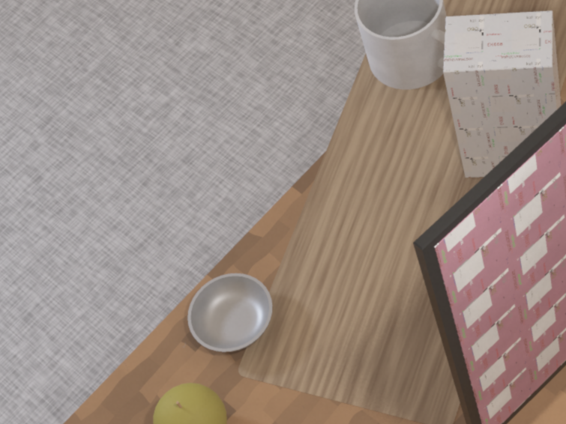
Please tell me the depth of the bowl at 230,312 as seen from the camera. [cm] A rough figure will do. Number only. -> 134
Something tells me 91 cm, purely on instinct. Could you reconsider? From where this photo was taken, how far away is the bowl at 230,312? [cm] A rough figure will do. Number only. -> 134
